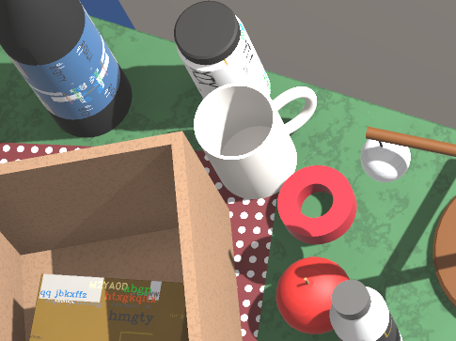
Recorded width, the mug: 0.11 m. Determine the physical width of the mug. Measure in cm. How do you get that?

Real size ≈ 11.0 cm (your figure)
No estimate is needed, so the answer is 11.0 cm.
